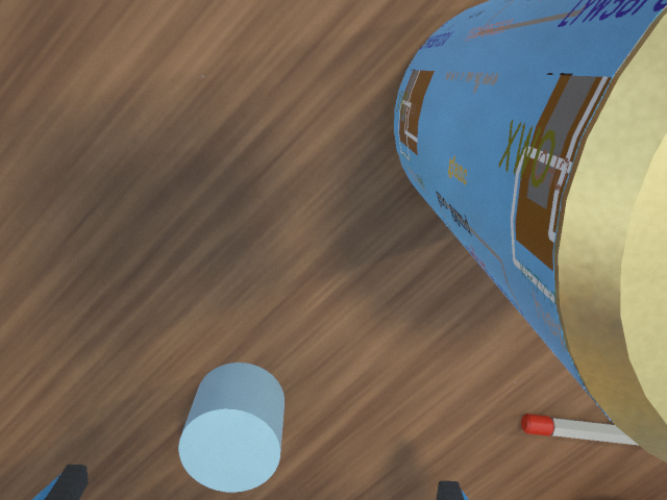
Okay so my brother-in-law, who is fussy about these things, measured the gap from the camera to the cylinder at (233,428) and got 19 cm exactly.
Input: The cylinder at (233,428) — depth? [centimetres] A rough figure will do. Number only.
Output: 19
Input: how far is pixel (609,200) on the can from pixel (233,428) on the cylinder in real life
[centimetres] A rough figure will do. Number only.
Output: 16
